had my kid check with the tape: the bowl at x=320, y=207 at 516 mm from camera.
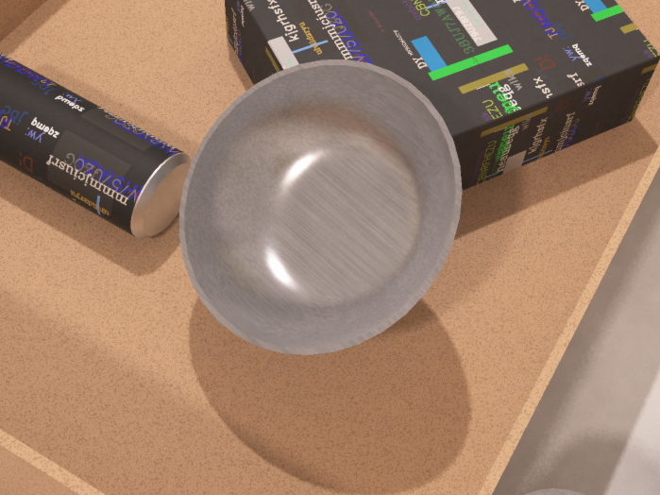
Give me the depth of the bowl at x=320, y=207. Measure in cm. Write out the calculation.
Depth: about 51.6 cm (your figure)
No estimate is needed, so the answer is 51.6 cm.
